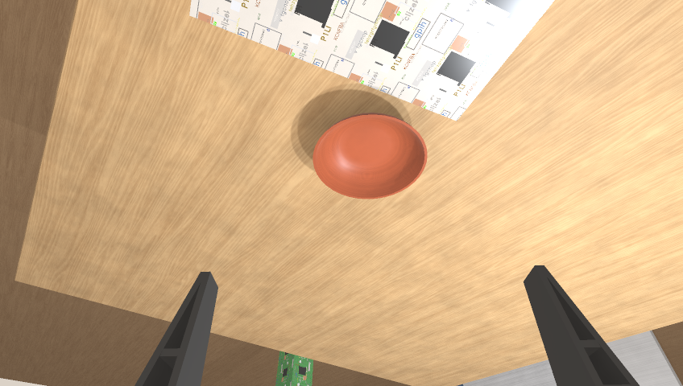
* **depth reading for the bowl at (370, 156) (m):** 0.467
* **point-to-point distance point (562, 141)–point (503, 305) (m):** 0.443
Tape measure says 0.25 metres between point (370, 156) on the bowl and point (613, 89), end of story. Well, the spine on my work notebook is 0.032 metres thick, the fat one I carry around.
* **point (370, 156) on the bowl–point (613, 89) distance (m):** 0.25
